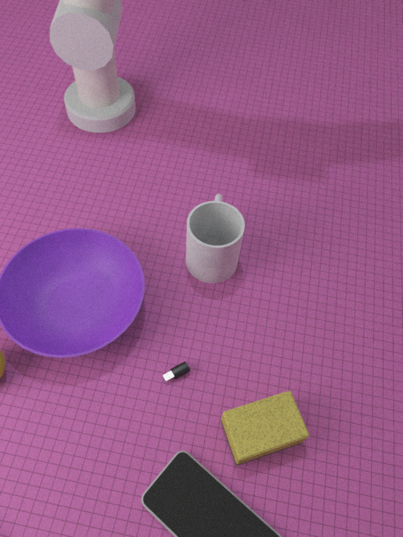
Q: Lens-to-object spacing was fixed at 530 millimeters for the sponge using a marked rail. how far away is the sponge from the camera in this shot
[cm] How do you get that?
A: Distance from the camera ≈ 53.0 cm, as given
There's nothing to calculate: the depth is 53.0 cm.
